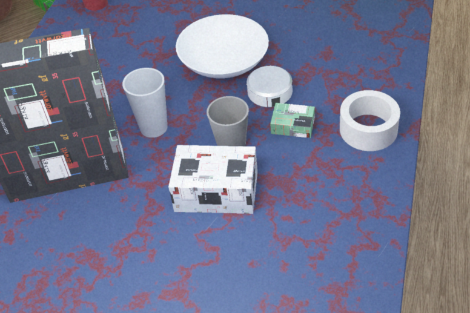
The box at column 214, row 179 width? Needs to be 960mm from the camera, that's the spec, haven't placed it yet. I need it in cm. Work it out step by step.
Depth ≈ 115.8 cm
Edges: (170, 178), (256, 180)
Size in pixels = √((256 − 170)² + (180 − 178)²) = 86 px
Focal length ≈ 720 px
True size = depth × size in pixels ÷ focal length = 115.8 × 86 ÷ 720 = 13.8 cm
